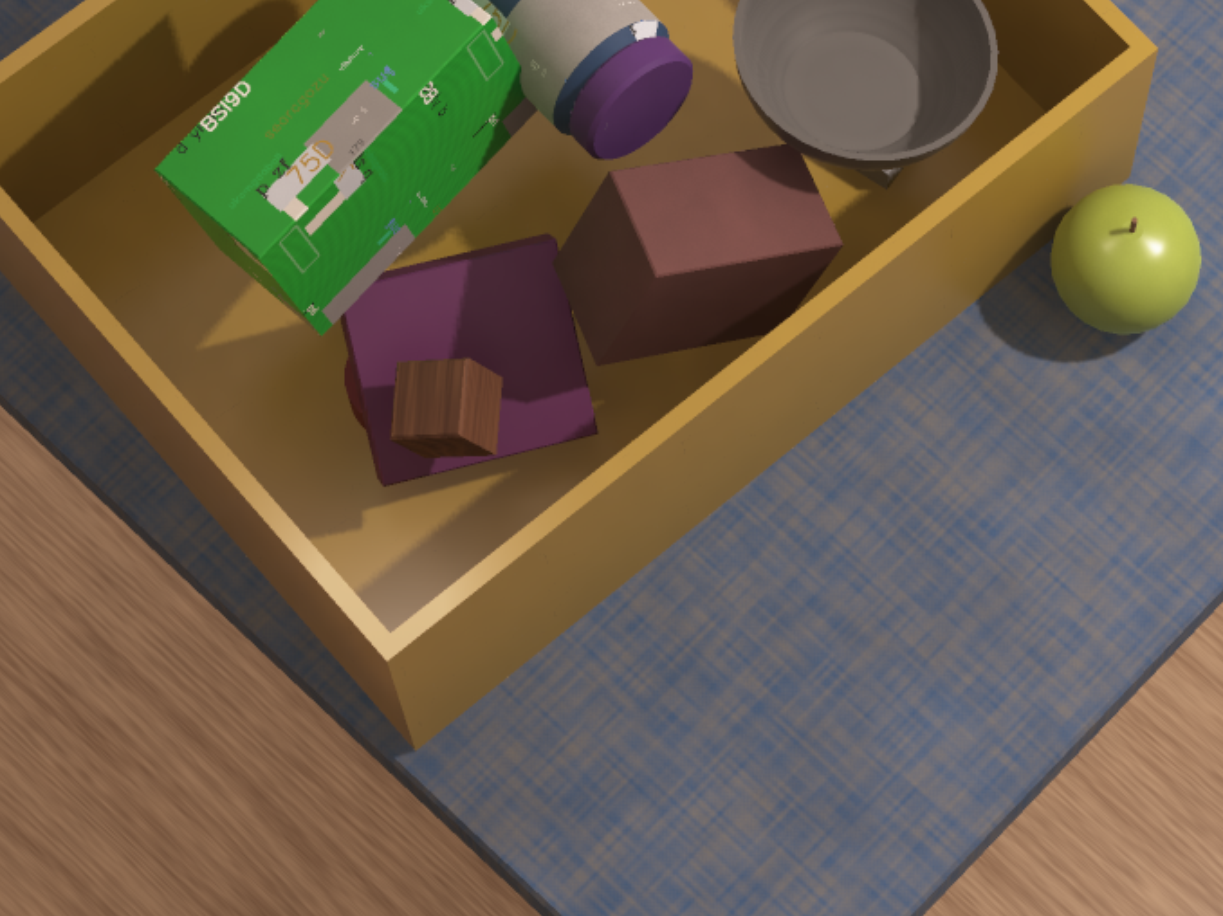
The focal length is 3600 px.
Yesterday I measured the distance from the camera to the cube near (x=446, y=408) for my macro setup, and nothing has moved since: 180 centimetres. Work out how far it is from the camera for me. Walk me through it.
Distance from the camera = 180.0 cm (given)
Answer: 180.0 cm
